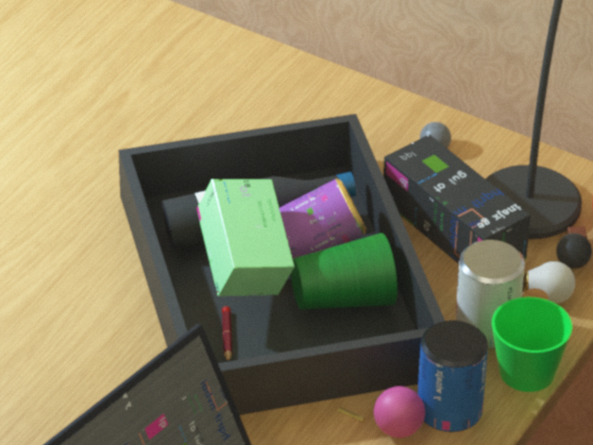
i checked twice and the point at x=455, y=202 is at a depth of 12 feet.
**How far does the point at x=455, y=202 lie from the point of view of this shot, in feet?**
12 feet

